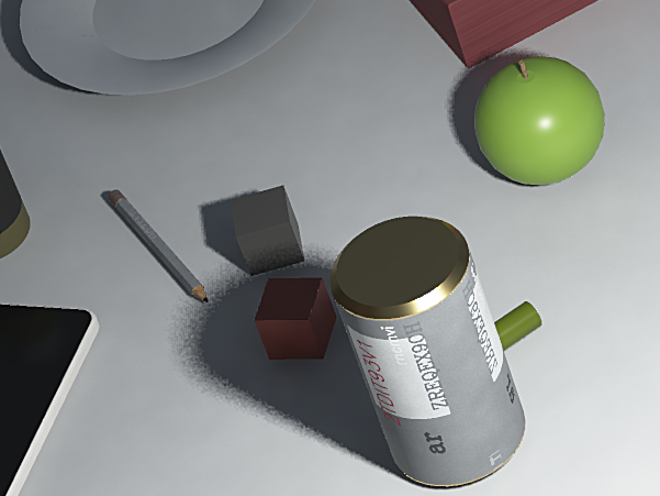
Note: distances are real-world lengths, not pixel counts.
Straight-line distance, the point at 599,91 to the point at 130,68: 0.3 metres.
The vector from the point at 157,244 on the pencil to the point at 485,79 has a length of 0.2 metres.
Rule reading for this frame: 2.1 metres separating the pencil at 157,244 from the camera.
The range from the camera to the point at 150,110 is 2.2 metres.
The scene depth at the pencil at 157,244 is 2.1 metres.
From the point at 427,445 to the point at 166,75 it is 0.4 metres.
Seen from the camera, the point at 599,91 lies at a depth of 2.1 metres.
